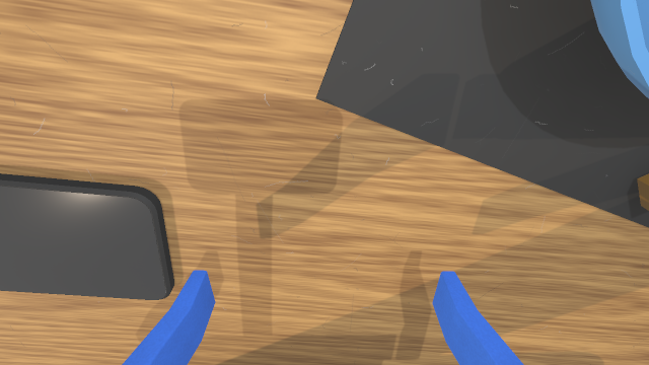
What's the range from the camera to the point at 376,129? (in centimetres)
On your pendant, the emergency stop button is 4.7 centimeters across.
13.4
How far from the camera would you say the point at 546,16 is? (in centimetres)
11.1
